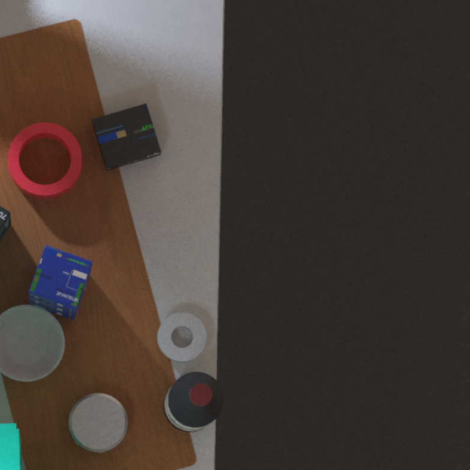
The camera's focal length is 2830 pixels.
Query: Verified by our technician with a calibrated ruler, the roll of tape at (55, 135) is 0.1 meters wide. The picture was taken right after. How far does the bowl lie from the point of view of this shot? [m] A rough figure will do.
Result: ~3.9 meters
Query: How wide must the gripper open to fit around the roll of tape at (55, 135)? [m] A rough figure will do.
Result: 0.1 meters
